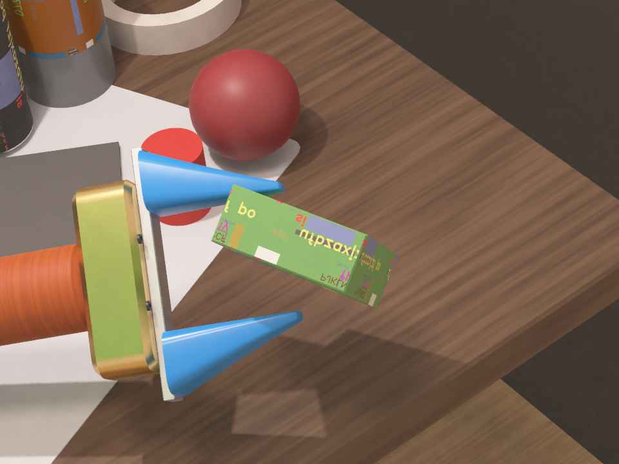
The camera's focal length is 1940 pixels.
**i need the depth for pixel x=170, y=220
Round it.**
114 cm

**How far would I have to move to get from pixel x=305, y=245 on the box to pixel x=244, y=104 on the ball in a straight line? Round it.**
23 cm

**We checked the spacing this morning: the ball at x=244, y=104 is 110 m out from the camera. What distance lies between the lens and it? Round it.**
Roughly 113 cm. The 110 m figure must have the wrong number or unit.

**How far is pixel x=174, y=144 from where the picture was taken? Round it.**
113 cm

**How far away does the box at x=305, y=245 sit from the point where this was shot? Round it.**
92 cm

